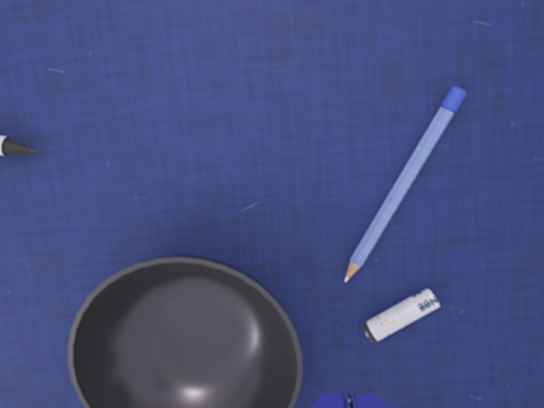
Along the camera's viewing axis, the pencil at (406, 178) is 270 mm out.
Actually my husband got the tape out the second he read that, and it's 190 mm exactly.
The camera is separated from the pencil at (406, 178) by 190 mm.
